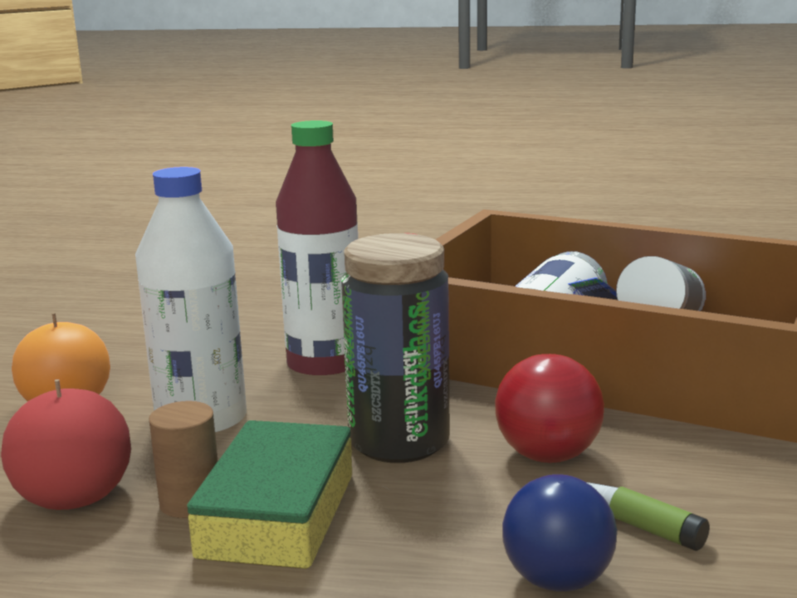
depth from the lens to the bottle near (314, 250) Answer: ~0.734 m
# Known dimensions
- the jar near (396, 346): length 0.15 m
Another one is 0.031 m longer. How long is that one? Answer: 0.181 m
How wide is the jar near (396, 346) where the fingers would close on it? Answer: ~0.067 m
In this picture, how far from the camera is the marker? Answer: ~0.578 m
